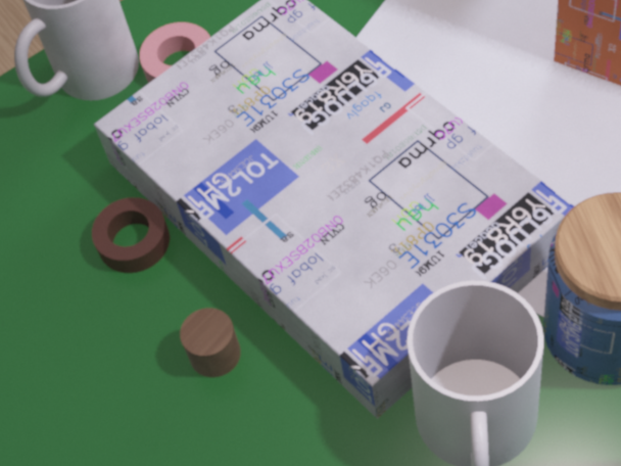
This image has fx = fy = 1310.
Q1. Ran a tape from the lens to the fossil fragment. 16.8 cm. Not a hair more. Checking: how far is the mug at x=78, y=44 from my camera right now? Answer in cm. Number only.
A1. 101.8

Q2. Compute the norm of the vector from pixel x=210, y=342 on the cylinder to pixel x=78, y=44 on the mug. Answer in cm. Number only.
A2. 27.3

